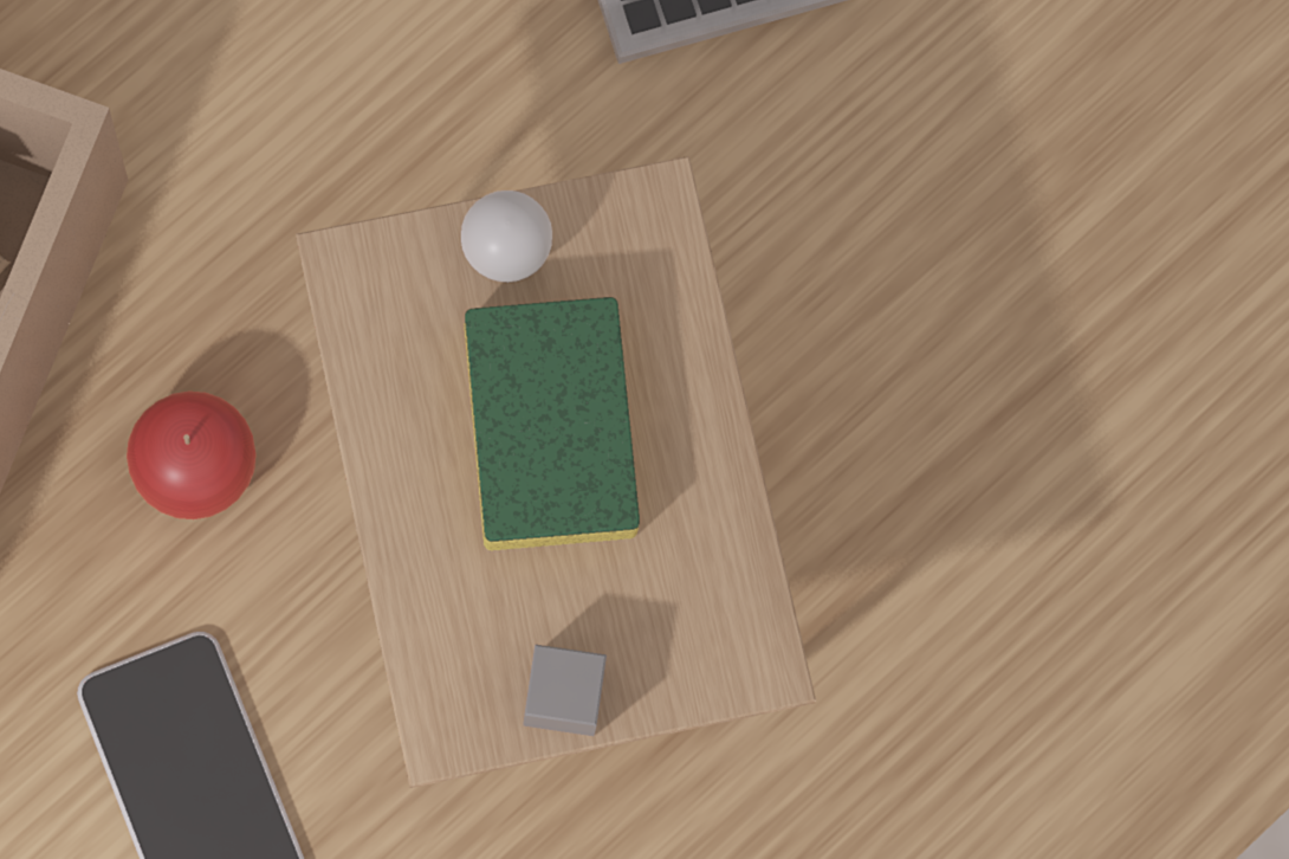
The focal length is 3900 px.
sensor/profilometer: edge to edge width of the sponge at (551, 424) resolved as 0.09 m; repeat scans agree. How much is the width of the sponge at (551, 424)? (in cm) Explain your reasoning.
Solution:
Real span ≈ 9.0 cm, as given
There's nothing to calculate: the width is 9.0 cm.
